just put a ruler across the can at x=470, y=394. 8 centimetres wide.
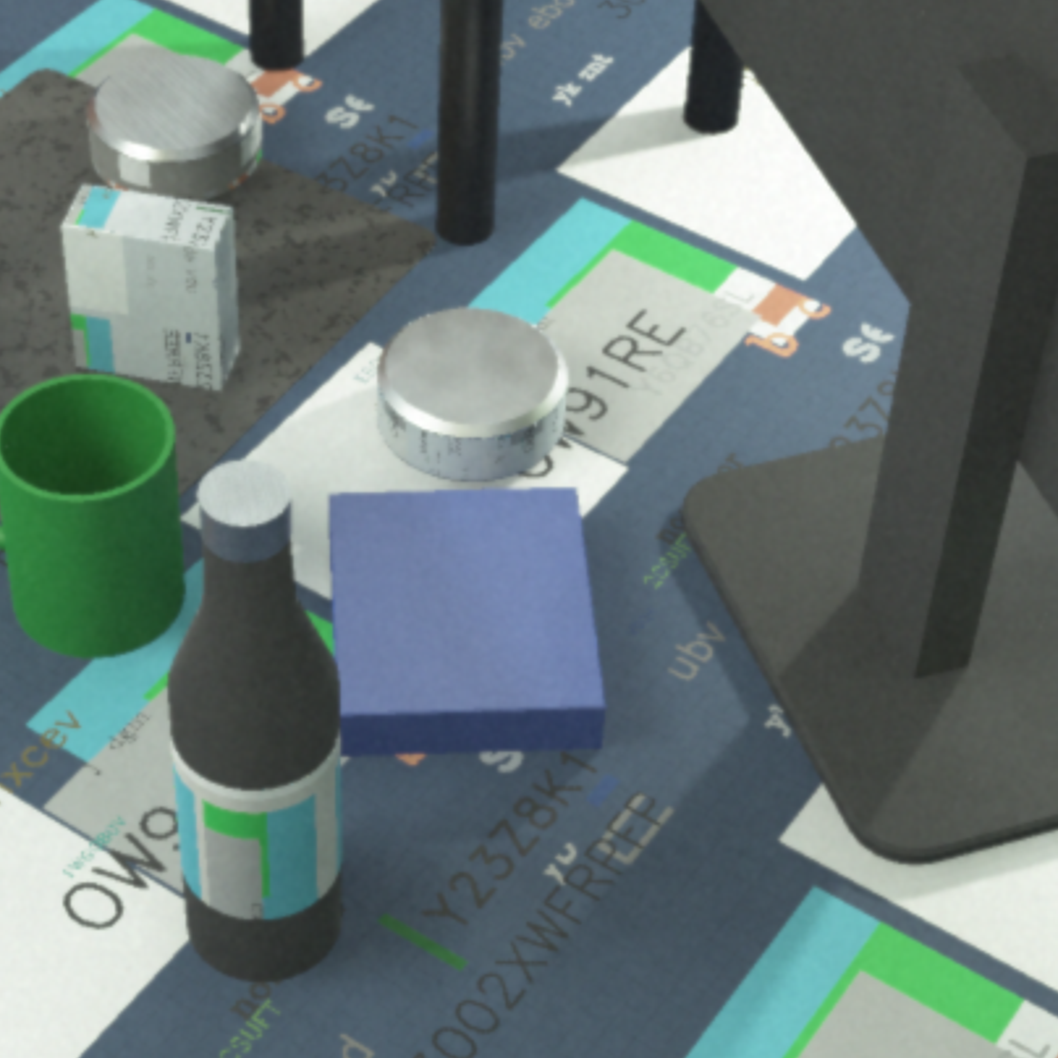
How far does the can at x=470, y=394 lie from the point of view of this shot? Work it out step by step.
Real size = 8.0 cm (given)
Opposite edges: (378, 395), (564, 395)
Size in the image = 564 - 378 = 186 px
Focal length ≈ 2730 px
Distance from the camera = focal length · real size / size in the image = 2730 · 8.0 / 186 = 117.4 cm
